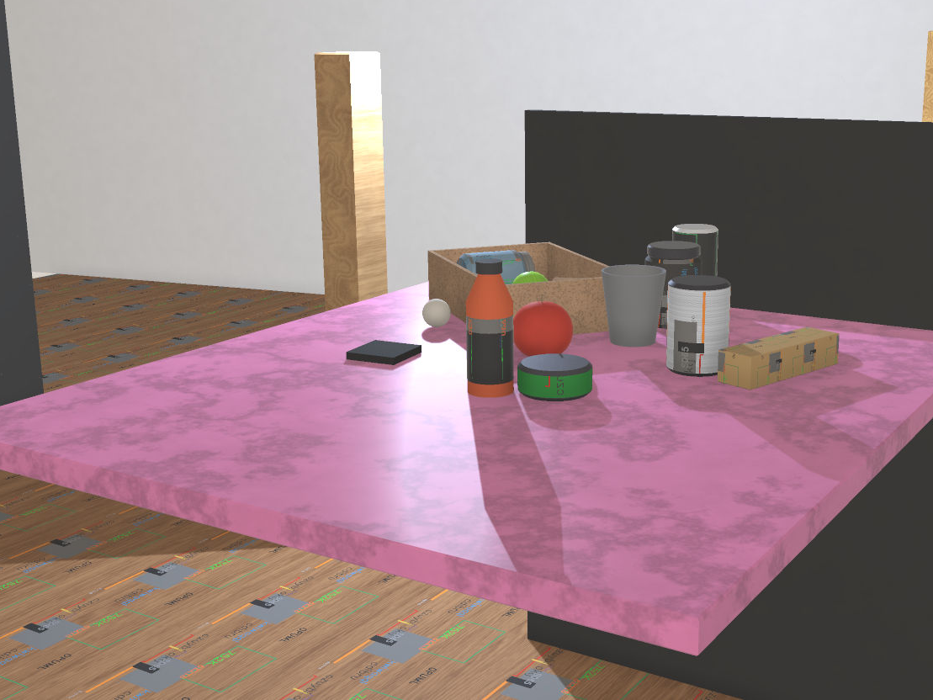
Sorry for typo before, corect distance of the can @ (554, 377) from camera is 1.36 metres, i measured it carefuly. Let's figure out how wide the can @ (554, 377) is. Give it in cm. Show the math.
Distance from the camera: about 136.0 cm (from the question)
Edge pixels: (517, 377), (591, 377)
Span in pixels = 591 - 517 = 74 px
Focal length: about 1270 px
Actual span = distance from the camera * span in pixels / focal length = 136.0 * 74 / 1270 = 7.9 cm
